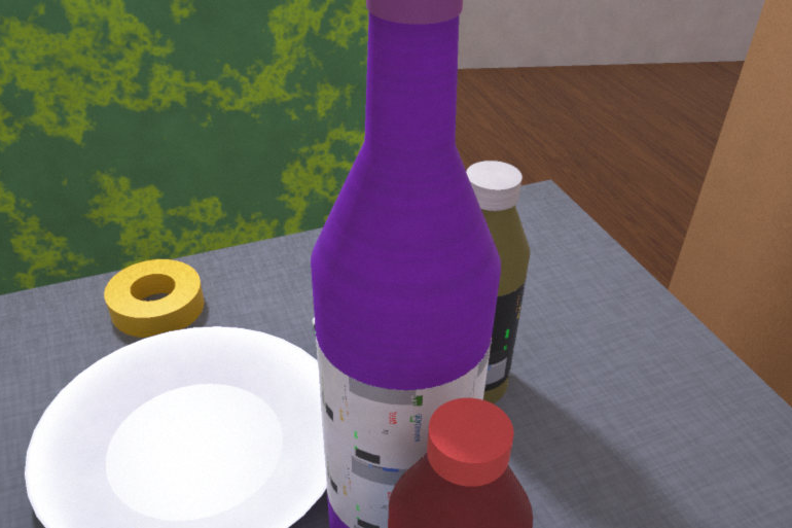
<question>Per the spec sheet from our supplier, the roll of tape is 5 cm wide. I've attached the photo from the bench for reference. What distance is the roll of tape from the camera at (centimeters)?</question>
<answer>approx. 43 cm</answer>
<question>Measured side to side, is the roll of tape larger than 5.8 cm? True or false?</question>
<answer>false</answer>
